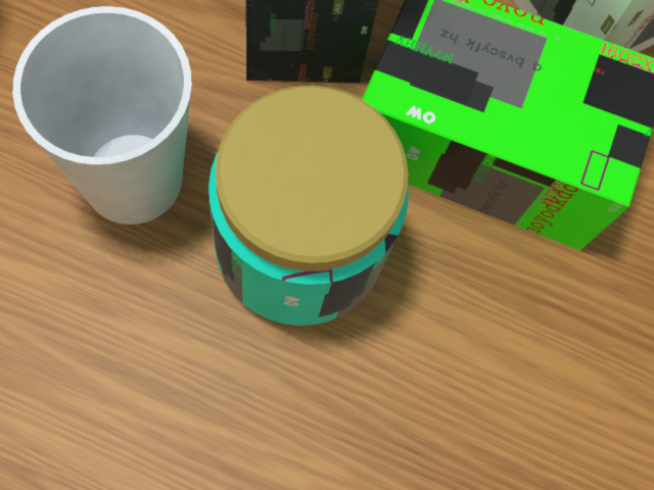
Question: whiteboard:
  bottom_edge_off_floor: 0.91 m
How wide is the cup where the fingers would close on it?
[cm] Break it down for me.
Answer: Distance from the camera ≈ 39.0 cm
Edge pixels: (49, 25), (181, 176)
Size in the image = √((181 - 49)² + (176 - 25)²) = 201 px
Focal length ≈ 890 px
Real size = distance from the camera · size in the image / focal length = 39.0 · 201 / 890 = 8.8 cm
